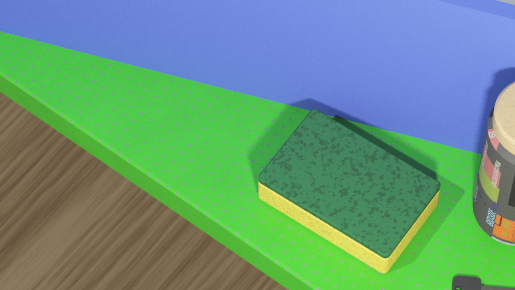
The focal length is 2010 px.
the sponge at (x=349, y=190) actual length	0.4ft
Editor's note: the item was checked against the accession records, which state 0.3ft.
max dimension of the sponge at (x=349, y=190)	0.3ft
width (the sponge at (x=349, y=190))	0.2ft
